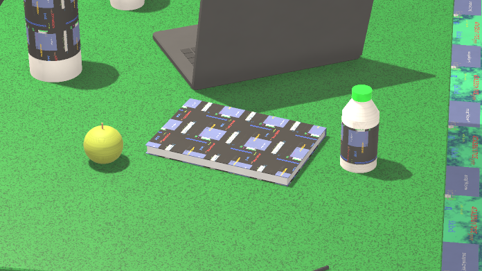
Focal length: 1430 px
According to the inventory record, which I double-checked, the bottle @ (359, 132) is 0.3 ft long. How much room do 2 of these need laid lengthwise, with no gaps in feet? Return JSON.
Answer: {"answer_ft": 0.6}
